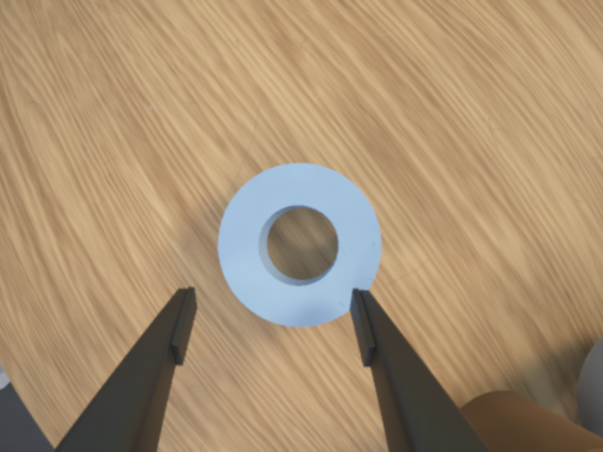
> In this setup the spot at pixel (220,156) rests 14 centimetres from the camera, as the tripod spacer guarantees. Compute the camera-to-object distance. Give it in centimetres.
14
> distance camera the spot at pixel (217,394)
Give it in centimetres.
13.9
